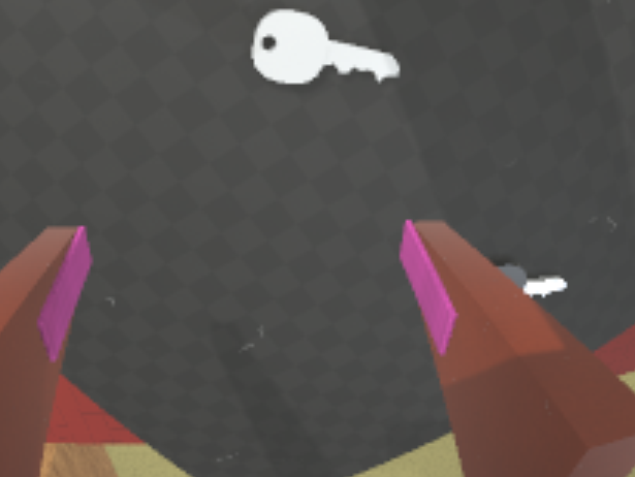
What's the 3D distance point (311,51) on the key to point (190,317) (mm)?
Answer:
96 mm
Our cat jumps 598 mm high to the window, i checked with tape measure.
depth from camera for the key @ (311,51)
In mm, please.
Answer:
129 mm
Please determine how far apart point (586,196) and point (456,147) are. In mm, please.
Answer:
58 mm
